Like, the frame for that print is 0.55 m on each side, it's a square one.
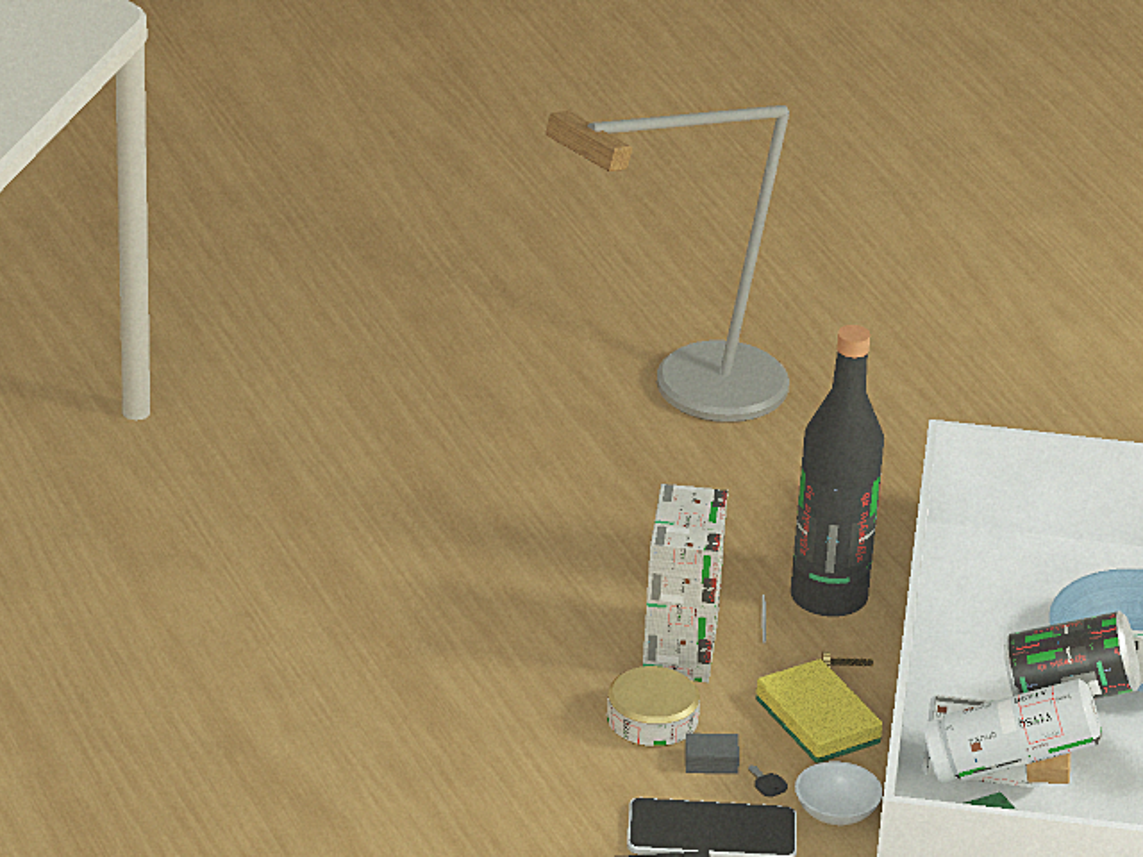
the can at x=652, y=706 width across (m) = 0.08
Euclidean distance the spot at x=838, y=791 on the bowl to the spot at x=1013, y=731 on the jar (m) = 0.19
